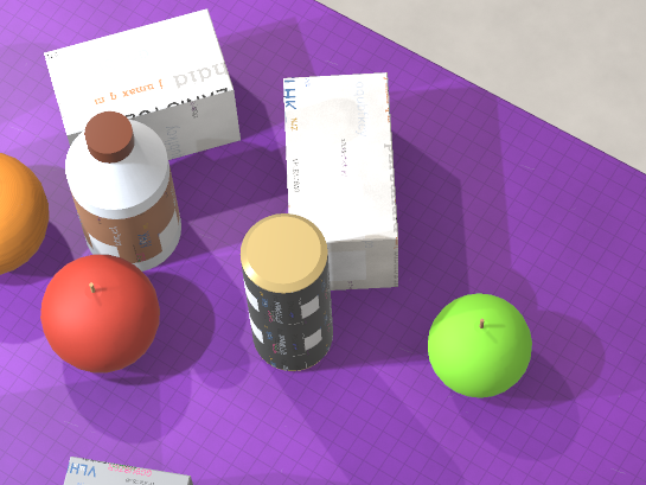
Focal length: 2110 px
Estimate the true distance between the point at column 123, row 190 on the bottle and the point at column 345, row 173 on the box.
0.14 m.

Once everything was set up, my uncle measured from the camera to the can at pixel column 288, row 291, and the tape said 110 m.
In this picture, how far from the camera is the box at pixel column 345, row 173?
1.36 m.

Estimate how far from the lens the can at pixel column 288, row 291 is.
I think there's been a mix-up: it looks like 1.26 m, not 110 m.

